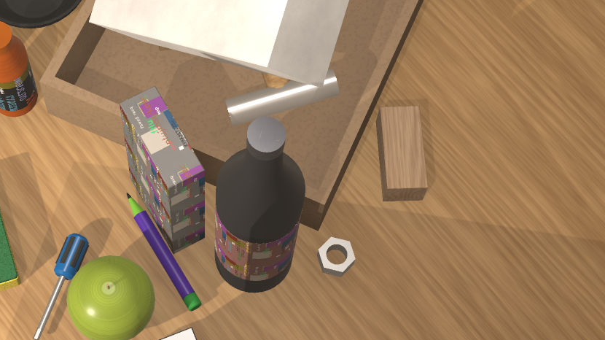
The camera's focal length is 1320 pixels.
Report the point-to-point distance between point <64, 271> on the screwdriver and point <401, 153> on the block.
~0.35 m.
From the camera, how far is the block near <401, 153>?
~1.3 m.
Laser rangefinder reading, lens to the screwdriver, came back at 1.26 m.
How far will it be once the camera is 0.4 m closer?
0.86 m.
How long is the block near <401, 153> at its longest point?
~0.09 m.
